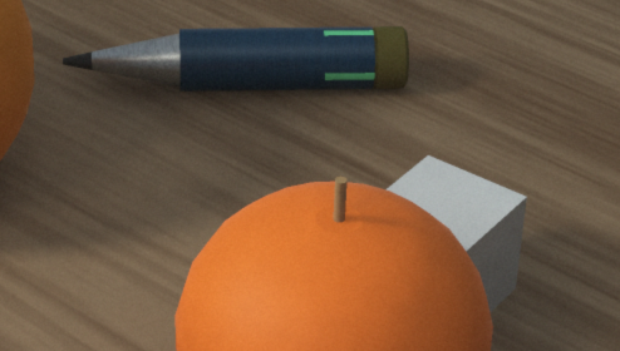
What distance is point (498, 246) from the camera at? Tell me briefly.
The camera sees point (498, 246) at a depth of 46.1 cm.

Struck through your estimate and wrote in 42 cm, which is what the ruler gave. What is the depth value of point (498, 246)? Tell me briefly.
The scene depth at point (498, 246) is 42 cm.

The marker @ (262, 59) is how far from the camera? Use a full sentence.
Relative to the camera, the marker @ (262, 59) sits at a depth of 49.3 cm.

